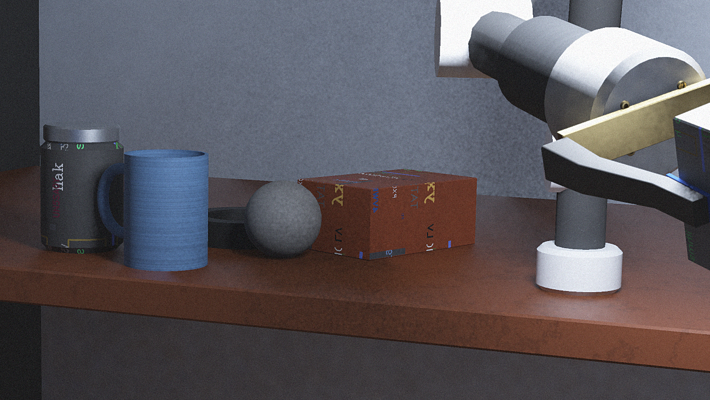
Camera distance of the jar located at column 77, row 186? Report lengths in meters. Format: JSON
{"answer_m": 1.273}
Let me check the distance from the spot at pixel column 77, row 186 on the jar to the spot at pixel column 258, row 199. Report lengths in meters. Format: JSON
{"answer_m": 0.158}
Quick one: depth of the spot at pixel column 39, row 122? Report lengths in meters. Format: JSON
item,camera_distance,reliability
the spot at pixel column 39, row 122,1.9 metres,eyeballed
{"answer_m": 1.961}
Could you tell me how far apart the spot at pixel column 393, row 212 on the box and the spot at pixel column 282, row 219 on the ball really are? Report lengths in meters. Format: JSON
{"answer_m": 0.107}
